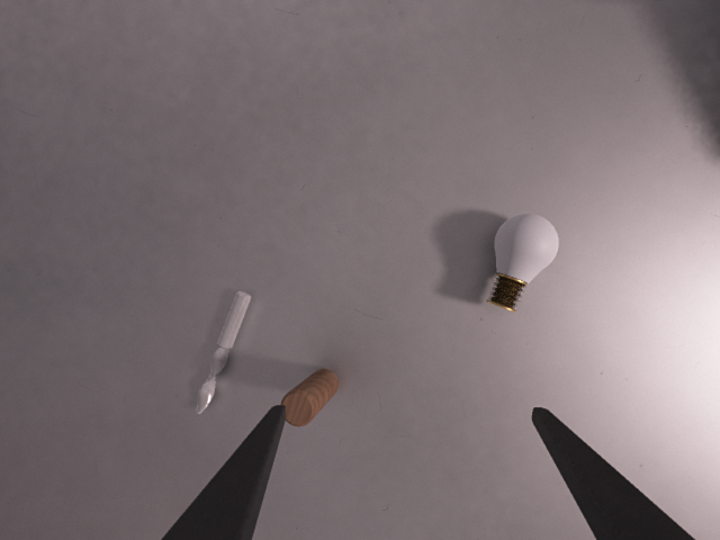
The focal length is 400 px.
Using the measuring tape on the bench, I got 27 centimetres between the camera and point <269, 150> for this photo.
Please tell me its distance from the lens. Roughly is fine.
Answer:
27 centimetres
